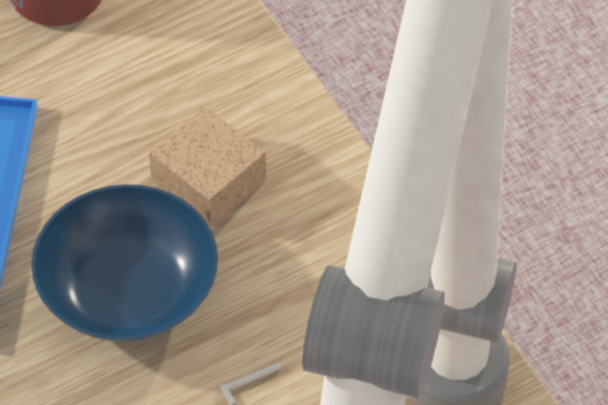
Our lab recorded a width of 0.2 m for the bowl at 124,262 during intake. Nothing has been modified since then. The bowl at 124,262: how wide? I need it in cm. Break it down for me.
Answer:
Real size = 20.0 cm (as stated)
Answer: 20.0 cm
